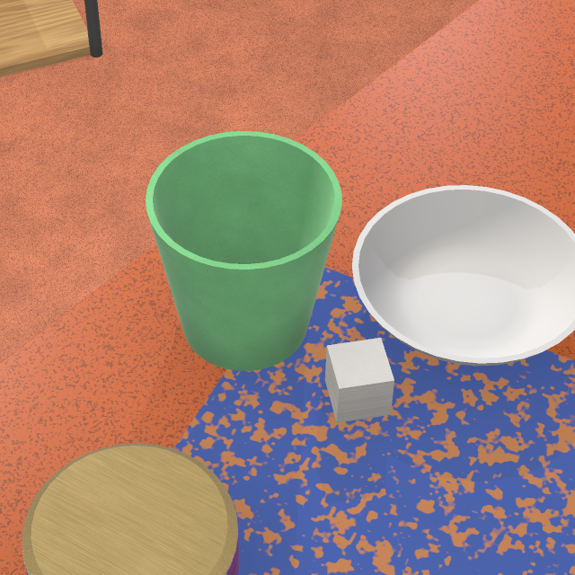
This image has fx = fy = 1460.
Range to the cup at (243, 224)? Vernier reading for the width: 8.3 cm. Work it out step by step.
Physical size ~ 8.3 cm (given)
Edges: (150, 223), (322, 272)
Size in pixels = sqrt((322 - 150)**2 + (272 - 223)**2) = 179 px
Distance = focal length * physical size / size in pixels = 1460 * 8.3 / 179 = 67.7 cm
